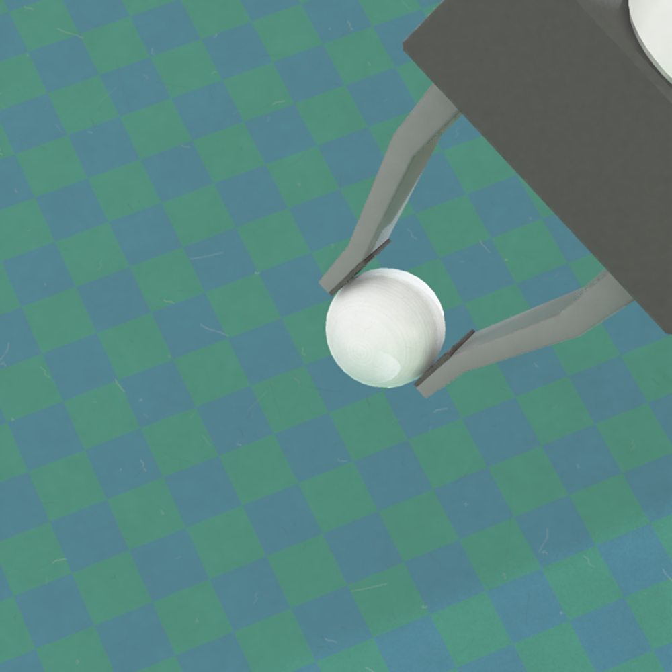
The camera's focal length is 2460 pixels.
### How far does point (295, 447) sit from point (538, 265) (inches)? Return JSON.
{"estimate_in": 10.5}

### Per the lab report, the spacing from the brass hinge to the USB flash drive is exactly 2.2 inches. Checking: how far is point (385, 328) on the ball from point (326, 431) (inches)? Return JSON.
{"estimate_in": 44.5}

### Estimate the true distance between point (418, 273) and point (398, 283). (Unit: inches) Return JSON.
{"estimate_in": 47}

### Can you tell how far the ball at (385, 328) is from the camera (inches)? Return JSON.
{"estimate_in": 34}

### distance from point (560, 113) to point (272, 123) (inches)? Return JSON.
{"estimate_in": 53.6}

